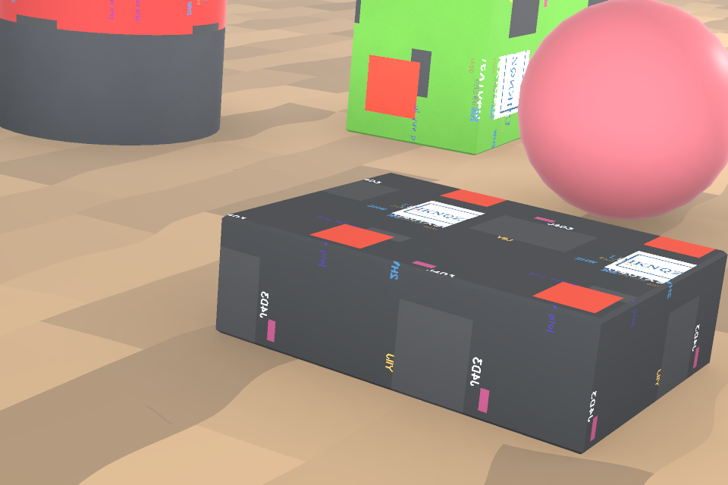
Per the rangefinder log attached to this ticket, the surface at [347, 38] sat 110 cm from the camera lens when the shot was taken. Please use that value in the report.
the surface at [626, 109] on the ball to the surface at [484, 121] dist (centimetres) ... 17
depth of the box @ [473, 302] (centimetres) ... 36
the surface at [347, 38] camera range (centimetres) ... 110
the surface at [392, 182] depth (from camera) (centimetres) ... 46
